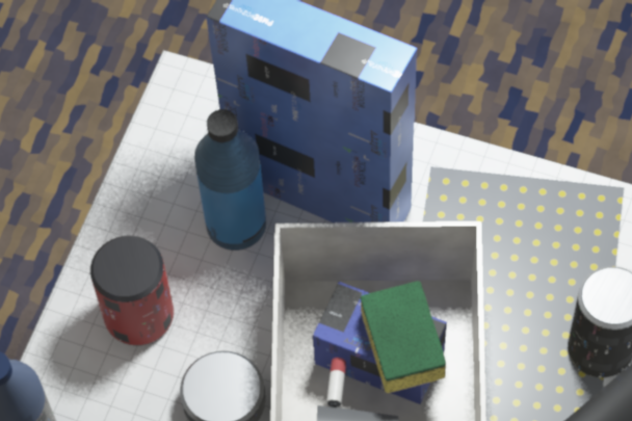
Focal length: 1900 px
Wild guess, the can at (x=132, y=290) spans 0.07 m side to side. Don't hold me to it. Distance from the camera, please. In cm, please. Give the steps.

Actual span ≈ 7.1 cm
Opposite edges: (98, 299), (167, 281)
Apparent span = √((167 - 98)² + (299 - 281)²) = 71 px
Depth = focal length × actual span / apparent span = 1900 × 7.1 / 71 = 190.0 cm
